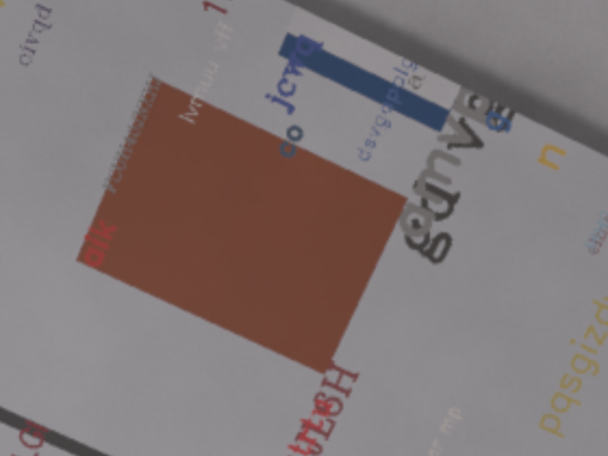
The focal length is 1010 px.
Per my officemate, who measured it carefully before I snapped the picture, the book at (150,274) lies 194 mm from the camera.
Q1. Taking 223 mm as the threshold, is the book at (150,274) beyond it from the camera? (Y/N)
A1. N

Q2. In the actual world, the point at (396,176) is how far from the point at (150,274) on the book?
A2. approximately 50 mm

